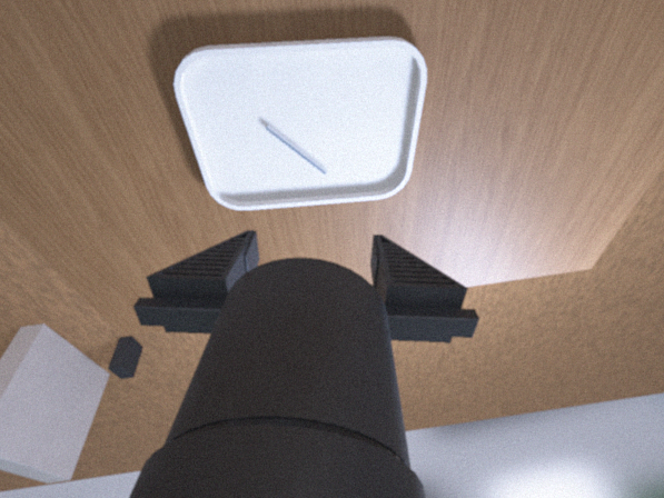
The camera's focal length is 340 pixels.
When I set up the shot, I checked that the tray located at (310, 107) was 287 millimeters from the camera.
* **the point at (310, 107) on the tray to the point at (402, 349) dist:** 2559 millimeters.
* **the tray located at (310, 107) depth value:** 287 millimeters.
